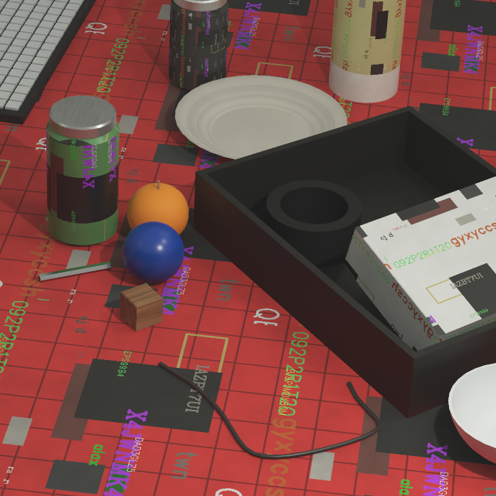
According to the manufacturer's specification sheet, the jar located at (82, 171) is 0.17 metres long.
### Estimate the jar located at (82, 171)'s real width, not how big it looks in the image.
0.08 metres

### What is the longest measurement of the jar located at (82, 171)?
0.17 metres

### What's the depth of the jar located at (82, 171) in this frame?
2.32 metres

